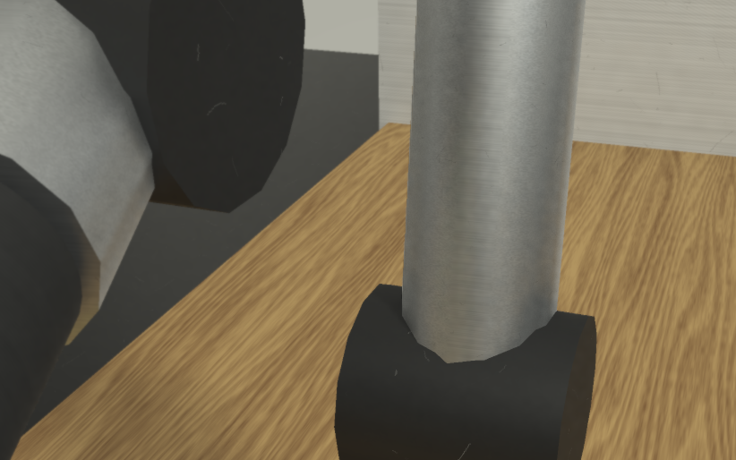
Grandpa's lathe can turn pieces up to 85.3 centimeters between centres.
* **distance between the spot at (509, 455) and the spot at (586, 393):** 5.1 centimeters.
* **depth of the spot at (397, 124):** 125.9 centimeters.
